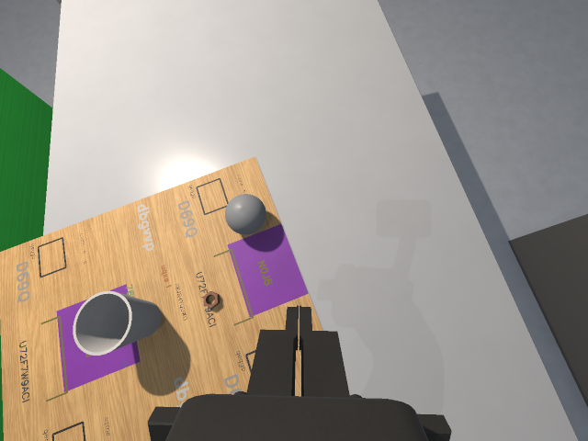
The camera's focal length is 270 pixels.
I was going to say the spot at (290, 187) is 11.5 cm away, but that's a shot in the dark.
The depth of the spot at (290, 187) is 41.9 cm.
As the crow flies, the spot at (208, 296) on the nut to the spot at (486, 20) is 220.4 cm.
